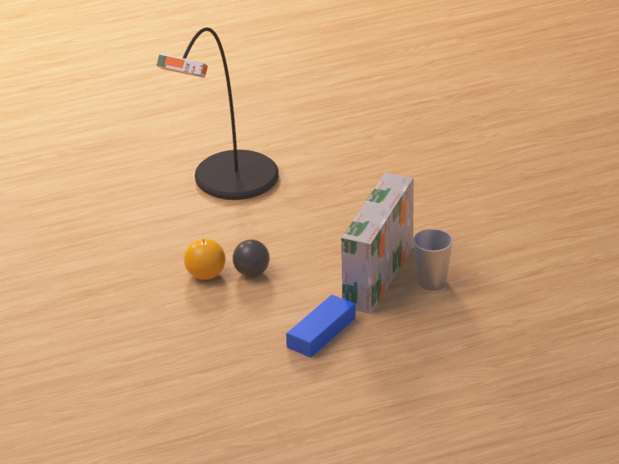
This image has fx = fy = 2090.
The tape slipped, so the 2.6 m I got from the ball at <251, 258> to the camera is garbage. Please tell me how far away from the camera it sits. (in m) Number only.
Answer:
3.87
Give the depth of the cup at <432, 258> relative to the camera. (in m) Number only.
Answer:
3.82
